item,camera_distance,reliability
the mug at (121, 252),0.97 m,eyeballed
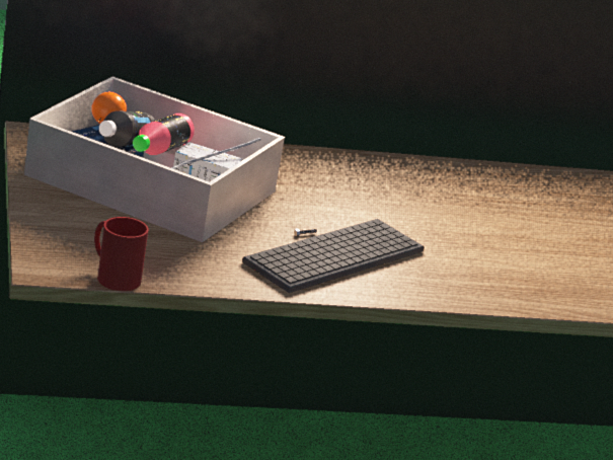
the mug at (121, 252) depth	3.31 m
